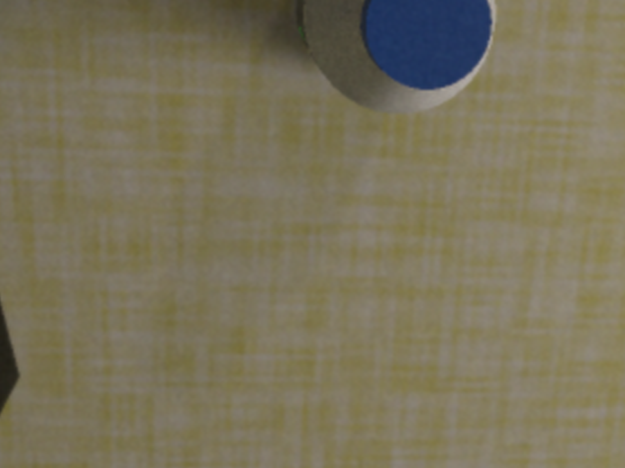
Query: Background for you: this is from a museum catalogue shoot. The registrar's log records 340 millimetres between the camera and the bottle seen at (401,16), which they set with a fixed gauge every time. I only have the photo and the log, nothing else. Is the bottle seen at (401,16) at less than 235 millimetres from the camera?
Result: No.
